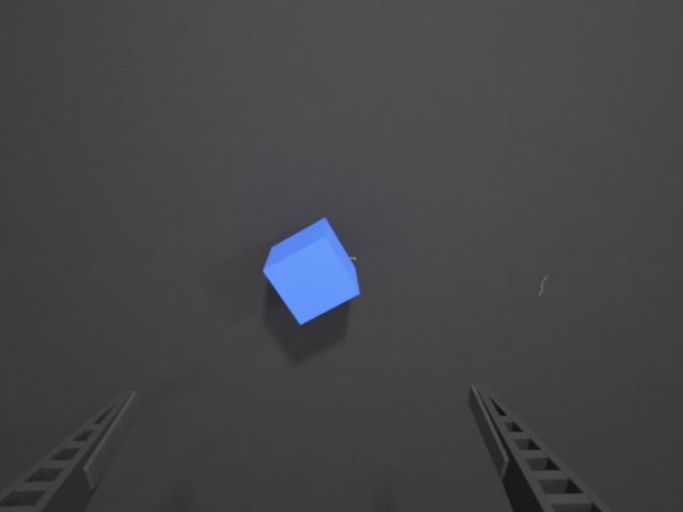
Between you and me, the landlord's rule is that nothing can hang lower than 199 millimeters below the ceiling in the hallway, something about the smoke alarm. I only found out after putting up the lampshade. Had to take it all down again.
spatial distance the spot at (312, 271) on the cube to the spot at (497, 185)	97 millimeters
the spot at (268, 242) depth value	194 millimeters
